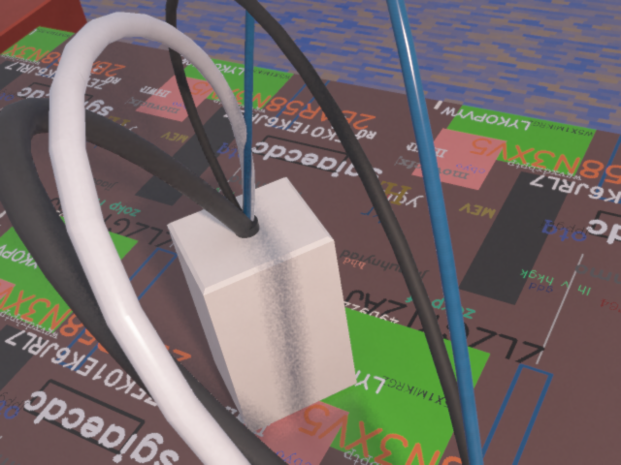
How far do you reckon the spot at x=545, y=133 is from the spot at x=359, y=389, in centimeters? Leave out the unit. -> 26.9
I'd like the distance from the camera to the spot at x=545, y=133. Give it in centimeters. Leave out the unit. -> 61.5
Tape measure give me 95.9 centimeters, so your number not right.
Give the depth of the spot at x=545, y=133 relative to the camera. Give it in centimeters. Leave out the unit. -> 95.9
